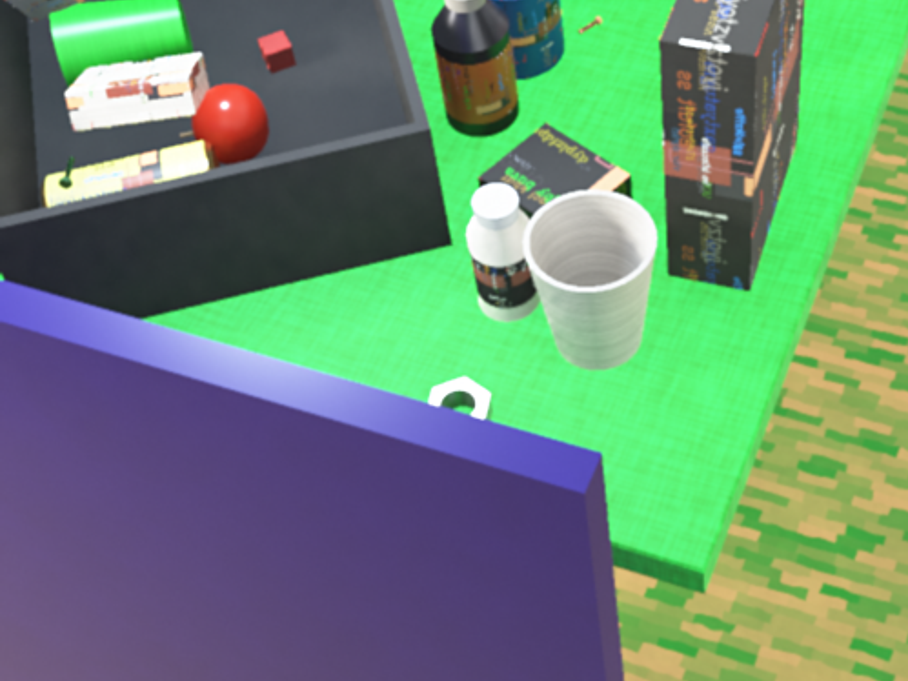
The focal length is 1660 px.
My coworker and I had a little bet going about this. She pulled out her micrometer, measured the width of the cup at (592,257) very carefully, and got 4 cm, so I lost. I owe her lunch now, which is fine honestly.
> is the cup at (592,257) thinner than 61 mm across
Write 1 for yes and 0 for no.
1
